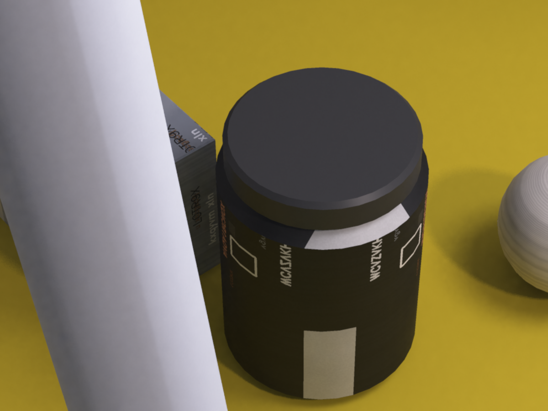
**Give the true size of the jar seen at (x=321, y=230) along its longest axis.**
about 136 millimetres

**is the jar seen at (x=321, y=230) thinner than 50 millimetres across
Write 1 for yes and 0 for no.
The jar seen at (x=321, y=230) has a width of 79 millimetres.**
0

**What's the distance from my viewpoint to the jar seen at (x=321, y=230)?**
about 574 millimetres

